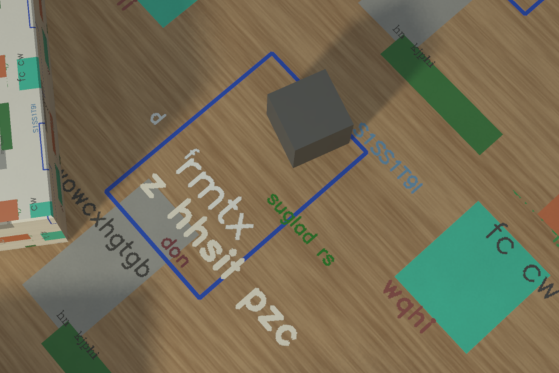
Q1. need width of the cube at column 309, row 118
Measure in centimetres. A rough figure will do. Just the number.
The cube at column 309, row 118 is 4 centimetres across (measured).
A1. 4

